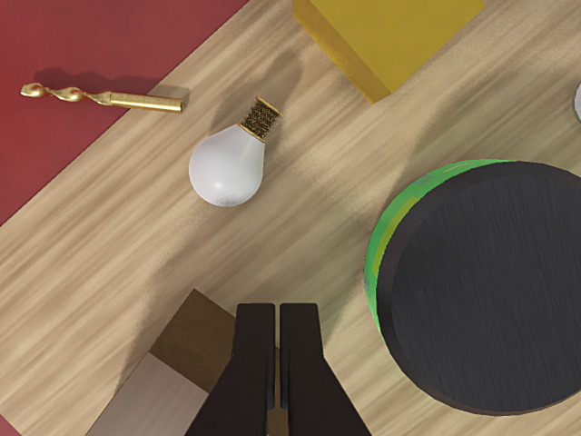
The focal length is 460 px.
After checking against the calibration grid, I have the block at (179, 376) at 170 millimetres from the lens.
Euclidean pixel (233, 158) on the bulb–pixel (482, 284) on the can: 120 millimetres
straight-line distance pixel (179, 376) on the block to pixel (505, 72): 205 millimetres
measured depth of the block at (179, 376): 170 millimetres
